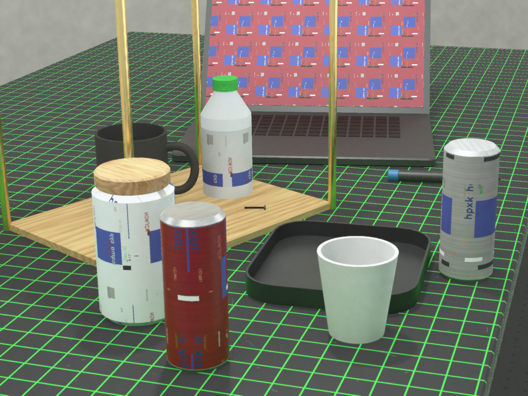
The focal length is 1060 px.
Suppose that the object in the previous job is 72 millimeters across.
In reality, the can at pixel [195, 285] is 52 millimeters wide.
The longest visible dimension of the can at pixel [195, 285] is 140 millimeters.
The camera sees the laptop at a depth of 1646 millimeters.
